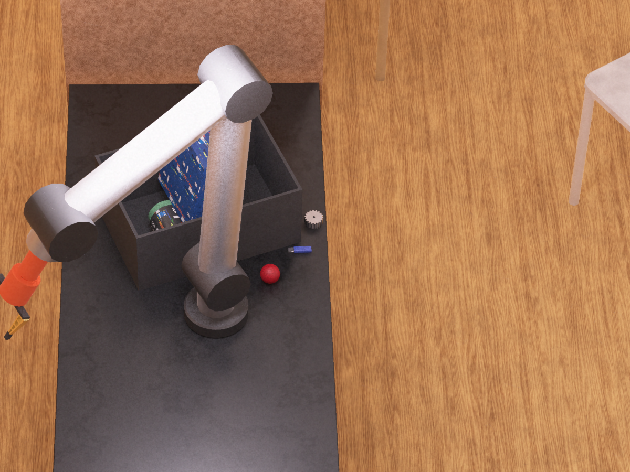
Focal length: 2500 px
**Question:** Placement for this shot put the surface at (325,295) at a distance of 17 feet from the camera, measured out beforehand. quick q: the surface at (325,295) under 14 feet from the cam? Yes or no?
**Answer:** No.

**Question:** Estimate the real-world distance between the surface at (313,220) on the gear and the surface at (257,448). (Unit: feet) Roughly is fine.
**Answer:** It comes to 2 feet.

